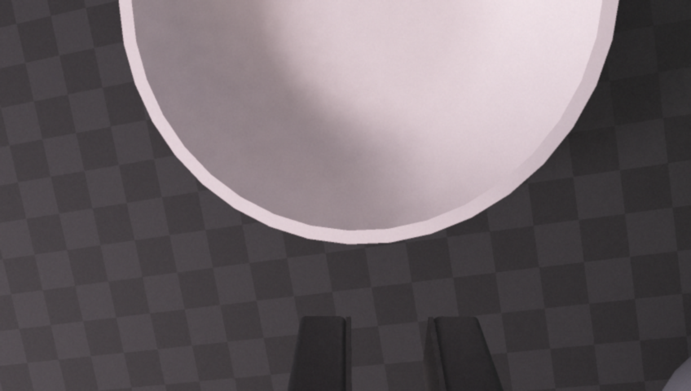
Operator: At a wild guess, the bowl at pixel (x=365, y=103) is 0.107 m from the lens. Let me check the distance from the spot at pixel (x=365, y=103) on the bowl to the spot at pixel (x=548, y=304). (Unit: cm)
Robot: 6.9 cm
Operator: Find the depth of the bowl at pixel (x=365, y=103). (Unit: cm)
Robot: 14 cm
